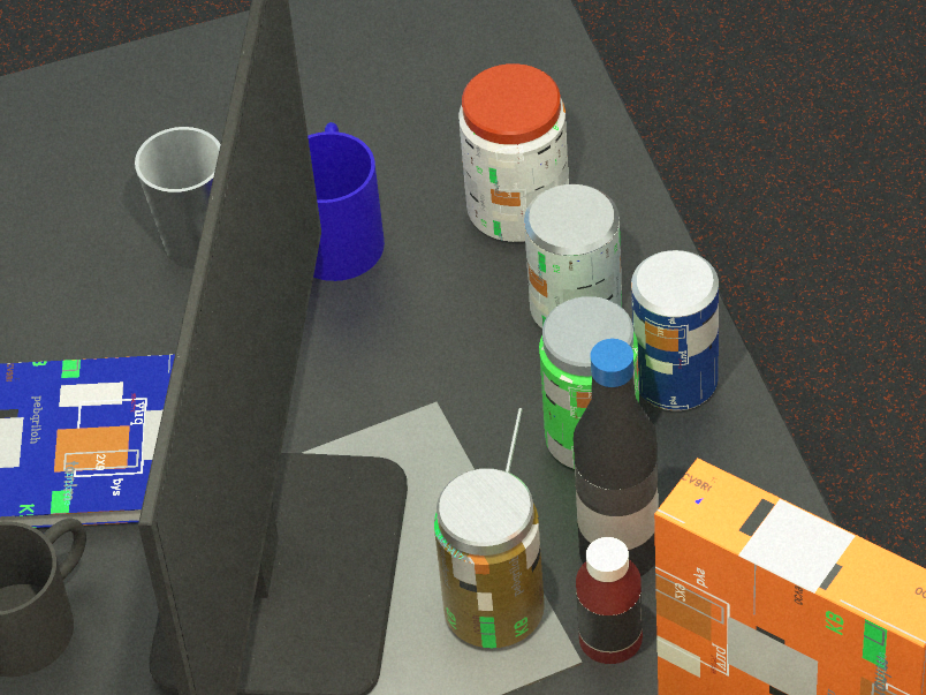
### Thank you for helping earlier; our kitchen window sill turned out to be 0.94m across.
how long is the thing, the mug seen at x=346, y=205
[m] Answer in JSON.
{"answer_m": 0.12}

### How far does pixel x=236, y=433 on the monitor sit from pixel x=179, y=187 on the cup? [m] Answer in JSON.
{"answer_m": 0.48}

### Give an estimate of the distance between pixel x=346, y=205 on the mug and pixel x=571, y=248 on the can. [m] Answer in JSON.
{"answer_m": 0.19}

